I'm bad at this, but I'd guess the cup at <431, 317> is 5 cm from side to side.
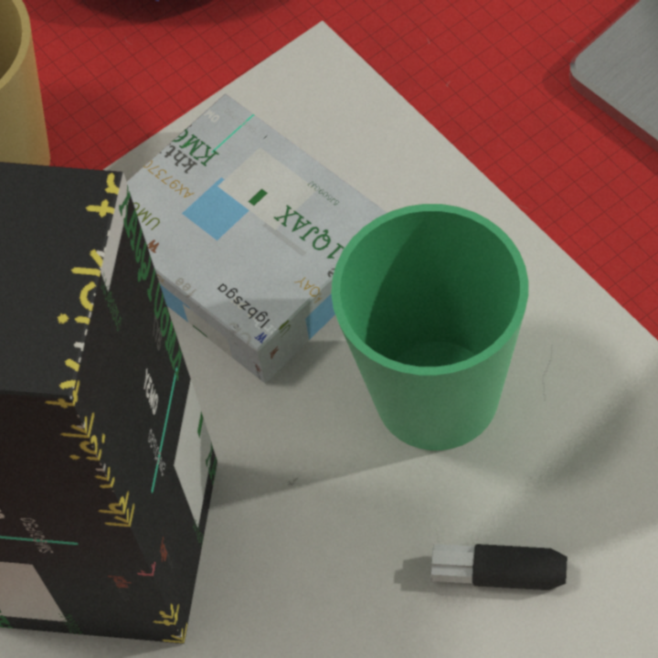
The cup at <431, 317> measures 6 cm across.
